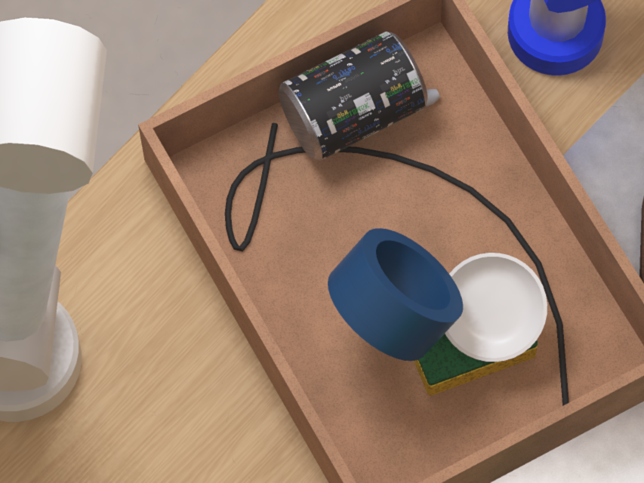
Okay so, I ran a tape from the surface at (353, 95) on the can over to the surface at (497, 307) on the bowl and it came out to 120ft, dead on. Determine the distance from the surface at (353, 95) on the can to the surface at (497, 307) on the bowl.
120ft can't be right. It looks like about 0.7ft.
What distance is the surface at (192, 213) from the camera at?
8ft
